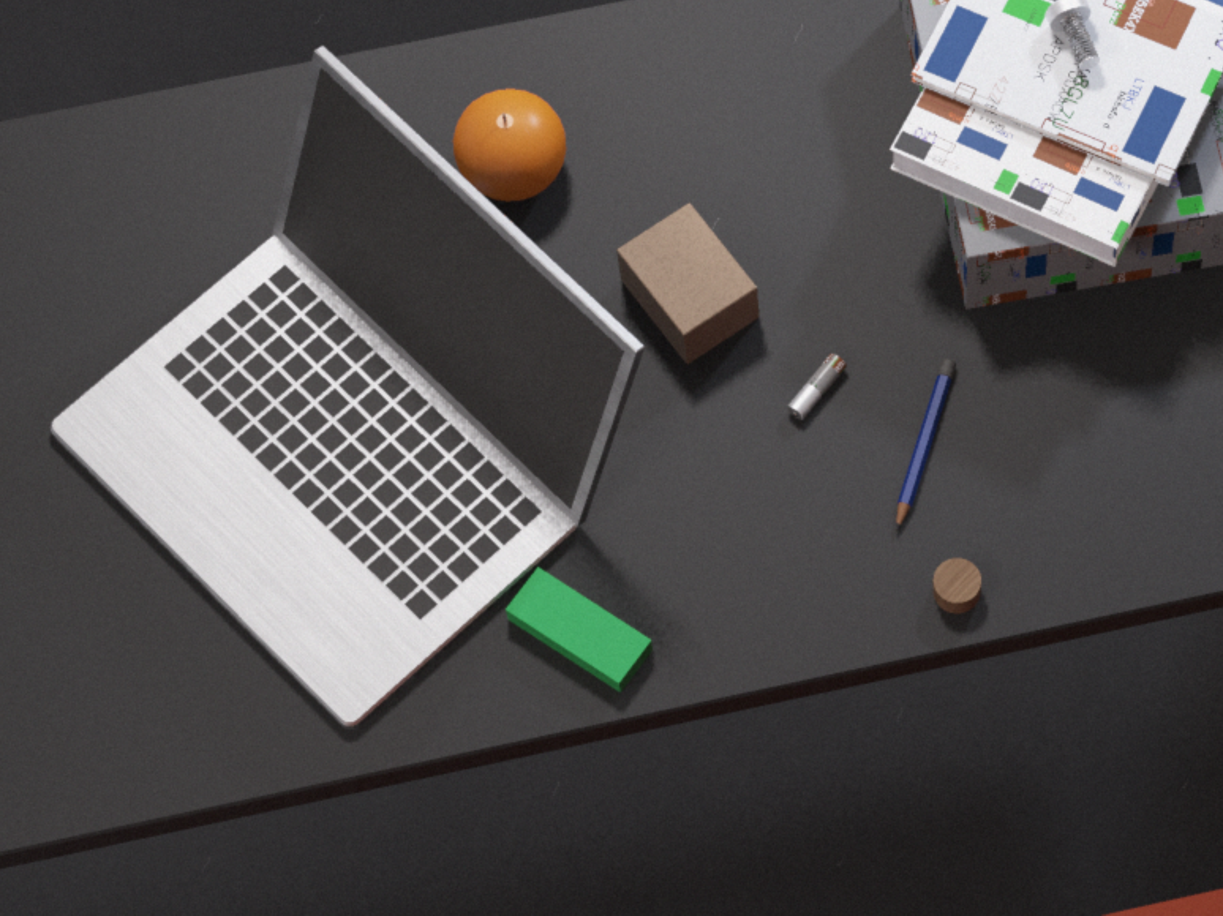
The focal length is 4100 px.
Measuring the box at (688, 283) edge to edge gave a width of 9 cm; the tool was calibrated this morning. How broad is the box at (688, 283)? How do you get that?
Actual size = 9.0 cm (your figure)
So the width is 9.0 cm.
